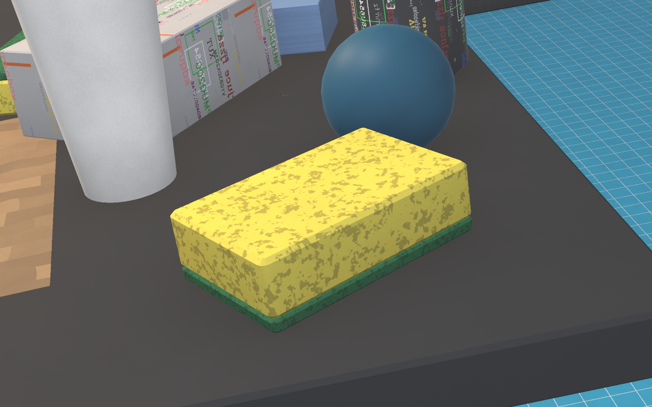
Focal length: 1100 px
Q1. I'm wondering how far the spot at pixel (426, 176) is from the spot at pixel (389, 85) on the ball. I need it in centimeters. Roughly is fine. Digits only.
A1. 7

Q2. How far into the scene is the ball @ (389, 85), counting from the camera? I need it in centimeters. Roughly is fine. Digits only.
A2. 51

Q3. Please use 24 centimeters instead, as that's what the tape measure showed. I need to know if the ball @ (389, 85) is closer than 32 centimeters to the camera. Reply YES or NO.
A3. YES

